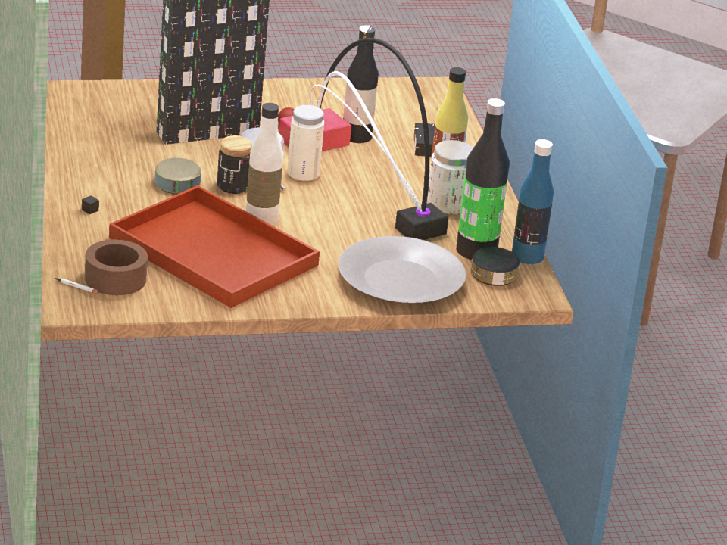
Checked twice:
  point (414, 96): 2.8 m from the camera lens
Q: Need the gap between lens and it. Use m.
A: 2.8 m
